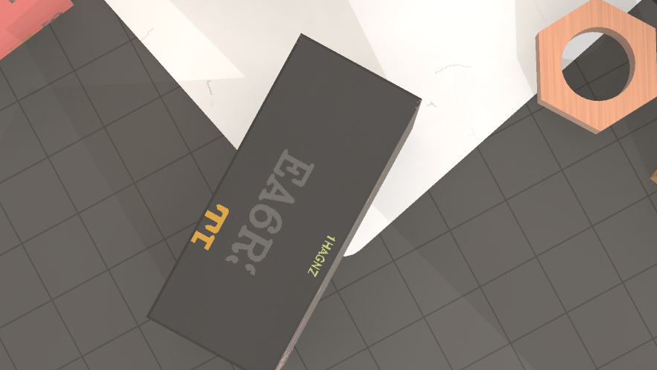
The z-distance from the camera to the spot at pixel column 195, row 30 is 1002 mm.
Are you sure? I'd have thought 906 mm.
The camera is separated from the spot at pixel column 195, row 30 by 1002 mm.
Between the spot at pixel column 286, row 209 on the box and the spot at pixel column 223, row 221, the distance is 18 mm.
